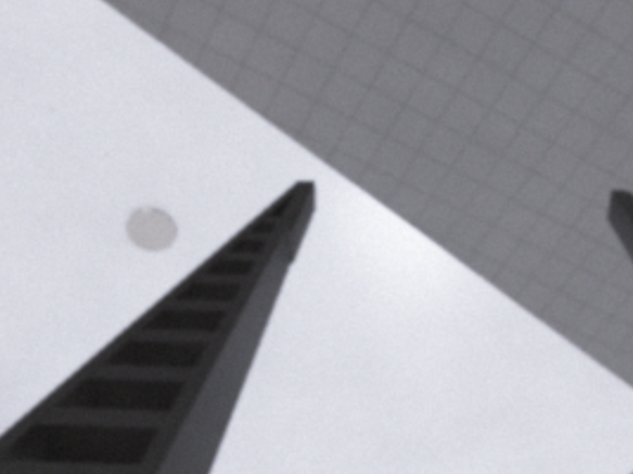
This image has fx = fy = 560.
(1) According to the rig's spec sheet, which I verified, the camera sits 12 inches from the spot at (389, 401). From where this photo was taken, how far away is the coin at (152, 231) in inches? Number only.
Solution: 10.2
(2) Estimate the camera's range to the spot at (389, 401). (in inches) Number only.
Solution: 12
